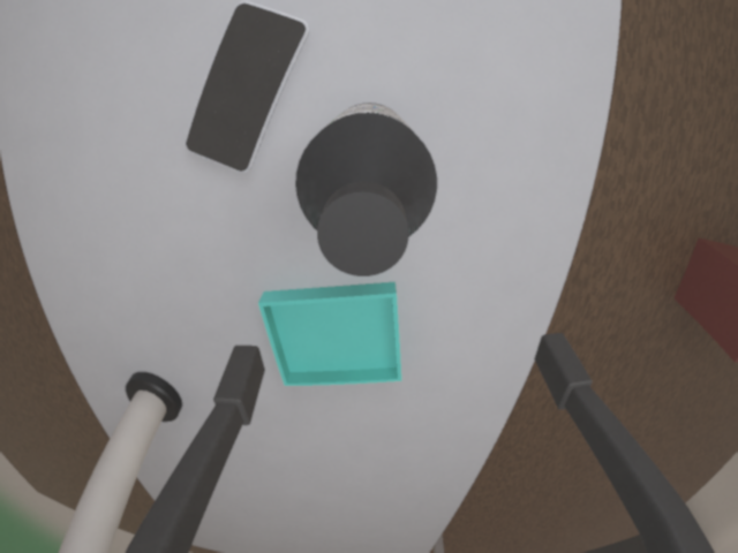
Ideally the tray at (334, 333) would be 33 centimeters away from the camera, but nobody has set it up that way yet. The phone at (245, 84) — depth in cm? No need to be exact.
26 centimeters
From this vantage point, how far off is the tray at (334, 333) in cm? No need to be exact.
39 centimeters
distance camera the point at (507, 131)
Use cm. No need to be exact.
29 centimeters
